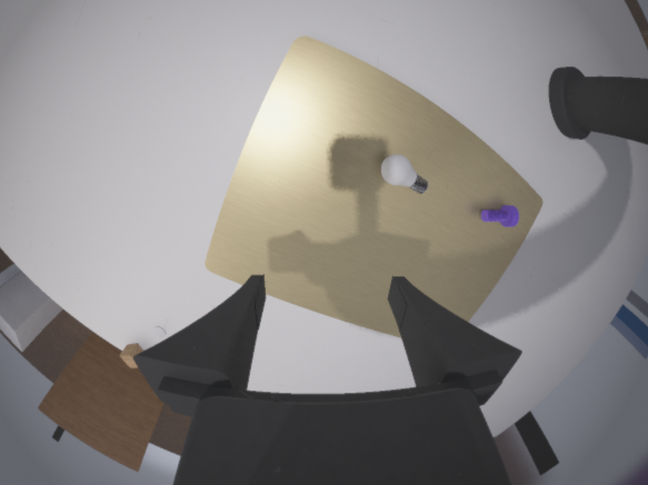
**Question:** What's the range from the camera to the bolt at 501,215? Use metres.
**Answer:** I'd say 0.219 m.

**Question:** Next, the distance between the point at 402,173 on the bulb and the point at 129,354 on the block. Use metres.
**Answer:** That's roughly 0.386 m.

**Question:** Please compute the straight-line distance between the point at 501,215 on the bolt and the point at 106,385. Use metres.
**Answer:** 2.275 m

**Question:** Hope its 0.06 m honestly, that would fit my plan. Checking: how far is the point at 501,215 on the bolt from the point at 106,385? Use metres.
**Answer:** I get 2.275 m.

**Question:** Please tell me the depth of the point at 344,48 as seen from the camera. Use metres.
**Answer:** About 0.169 m from the camera.

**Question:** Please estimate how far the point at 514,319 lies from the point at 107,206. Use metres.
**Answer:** Straight line: 0.548 m.

